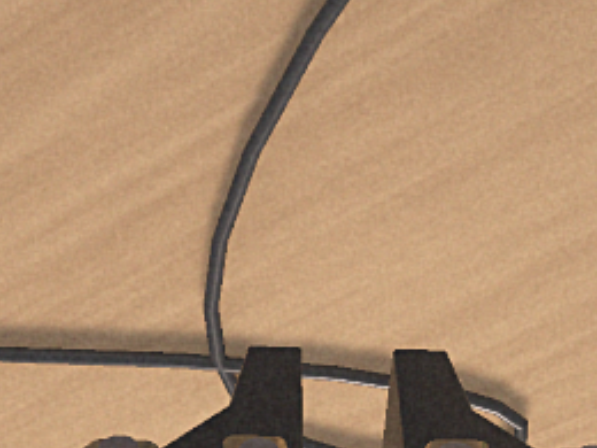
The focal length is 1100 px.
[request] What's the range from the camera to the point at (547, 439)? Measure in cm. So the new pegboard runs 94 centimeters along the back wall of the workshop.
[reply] 31 centimeters
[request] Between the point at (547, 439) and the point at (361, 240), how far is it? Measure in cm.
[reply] 8.7 centimeters
